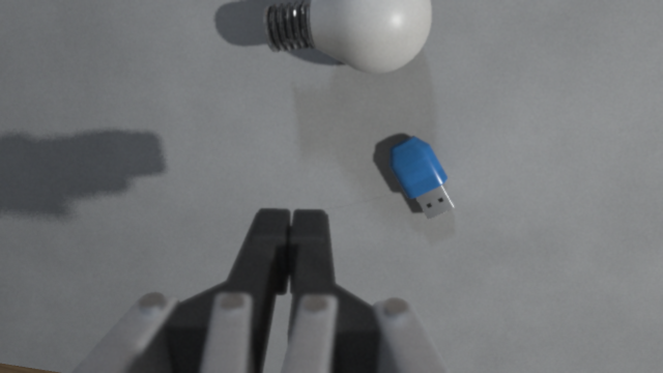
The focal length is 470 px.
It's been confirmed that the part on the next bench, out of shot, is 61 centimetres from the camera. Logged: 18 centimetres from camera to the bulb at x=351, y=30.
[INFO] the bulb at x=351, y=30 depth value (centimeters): 18
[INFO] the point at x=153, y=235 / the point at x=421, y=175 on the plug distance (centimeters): 16.7
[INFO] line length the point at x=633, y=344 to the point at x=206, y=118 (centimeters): 25.9
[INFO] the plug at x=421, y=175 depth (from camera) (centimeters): 22.8
